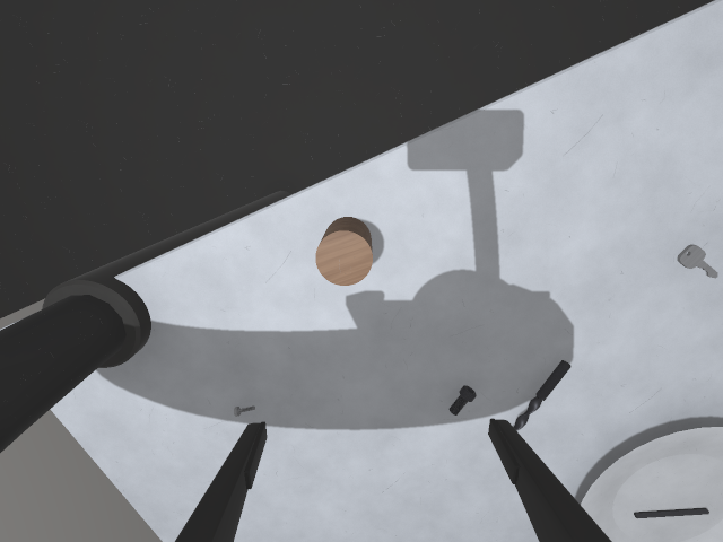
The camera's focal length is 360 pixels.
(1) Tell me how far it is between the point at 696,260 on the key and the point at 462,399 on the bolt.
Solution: About 24.4 centimeters.
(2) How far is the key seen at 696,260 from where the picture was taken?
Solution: About 31.9 centimeters.
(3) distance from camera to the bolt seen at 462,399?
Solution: About 35.8 centimeters.
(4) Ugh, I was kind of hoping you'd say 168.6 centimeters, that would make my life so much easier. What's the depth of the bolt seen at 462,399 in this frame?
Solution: About 35.8 centimeters.
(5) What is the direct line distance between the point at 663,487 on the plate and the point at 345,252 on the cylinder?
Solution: About 45.4 centimeters.
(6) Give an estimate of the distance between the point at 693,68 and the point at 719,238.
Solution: About 14.7 centimeters.
